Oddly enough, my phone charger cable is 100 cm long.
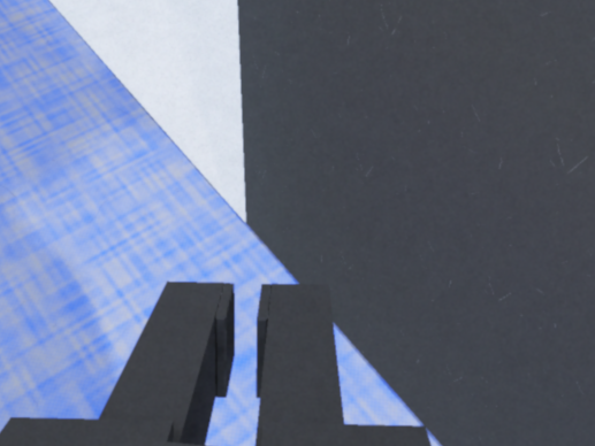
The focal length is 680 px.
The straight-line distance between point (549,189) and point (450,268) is 19 cm.
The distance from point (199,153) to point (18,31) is 97 cm.
